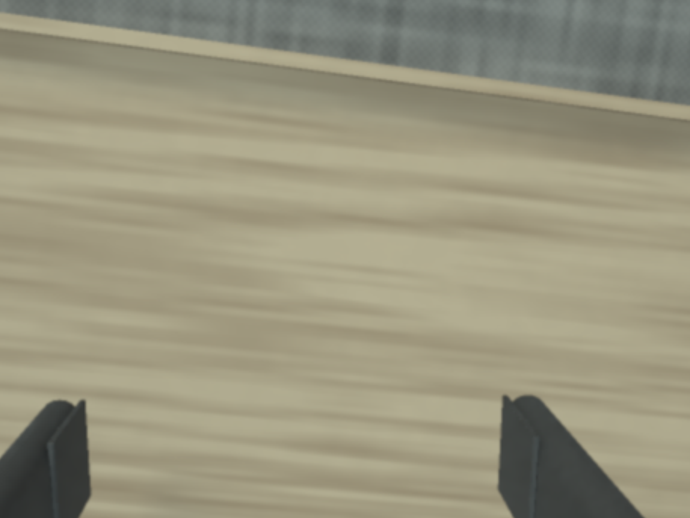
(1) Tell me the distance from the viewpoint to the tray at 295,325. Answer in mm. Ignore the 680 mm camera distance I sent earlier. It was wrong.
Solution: 187
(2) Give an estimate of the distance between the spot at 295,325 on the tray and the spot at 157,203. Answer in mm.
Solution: 47
